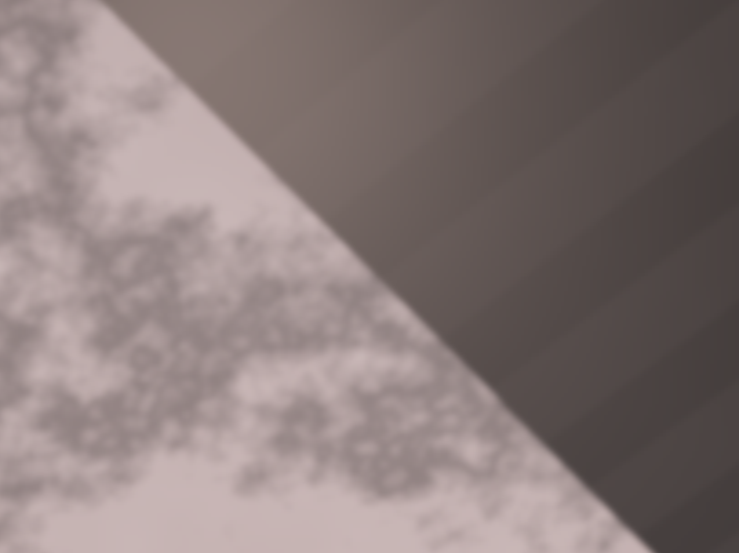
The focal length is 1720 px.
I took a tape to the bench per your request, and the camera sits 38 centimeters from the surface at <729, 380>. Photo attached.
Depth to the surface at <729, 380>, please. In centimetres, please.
38 centimeters
